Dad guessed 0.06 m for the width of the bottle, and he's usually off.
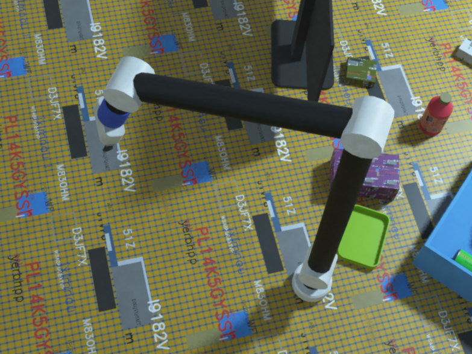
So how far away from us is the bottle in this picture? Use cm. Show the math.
Actual span ≈ 6.1 cm
Edge pixels: (426, 107), (447, 119)
Apparent span = √((447 − 426)² + (119 − 107)²) = 24 px
Focal length ≈ 850 px
Depth = focal length × actual span / apparent span = 850 × 6.1 / 24 = 216.0 cm
